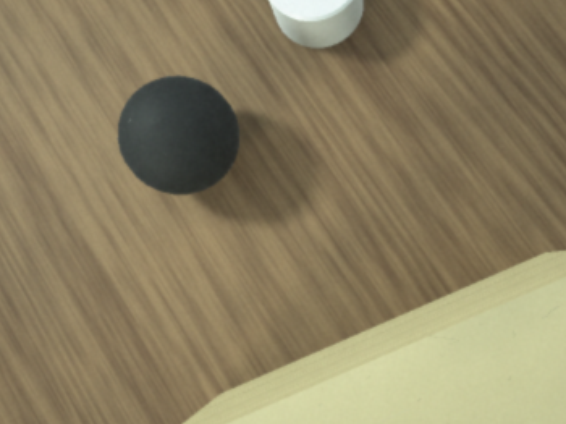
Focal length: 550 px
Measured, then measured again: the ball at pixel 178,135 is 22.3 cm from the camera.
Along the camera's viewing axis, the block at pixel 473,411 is 15 cm out.
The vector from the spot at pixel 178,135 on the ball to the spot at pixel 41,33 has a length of 12.7 cm.
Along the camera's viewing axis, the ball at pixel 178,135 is 22.3 cm out.
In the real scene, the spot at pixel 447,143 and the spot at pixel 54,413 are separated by 22.7 cm, point to point.
